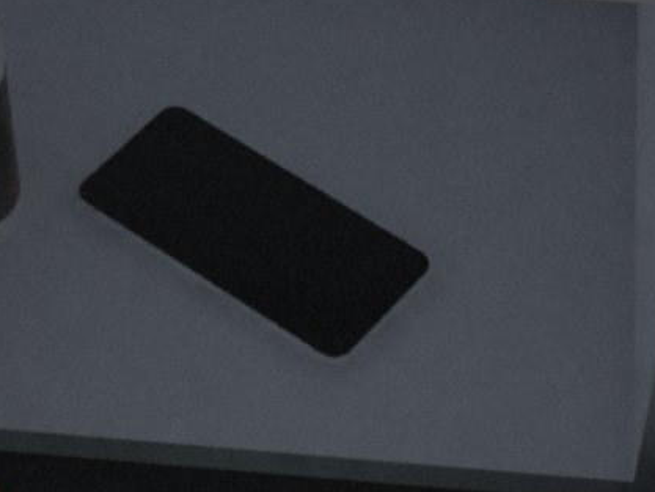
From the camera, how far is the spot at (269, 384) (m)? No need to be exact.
1.06
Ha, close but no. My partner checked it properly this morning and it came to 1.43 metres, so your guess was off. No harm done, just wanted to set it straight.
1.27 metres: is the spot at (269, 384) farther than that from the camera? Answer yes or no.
yes
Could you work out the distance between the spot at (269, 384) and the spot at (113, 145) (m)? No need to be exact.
0.21
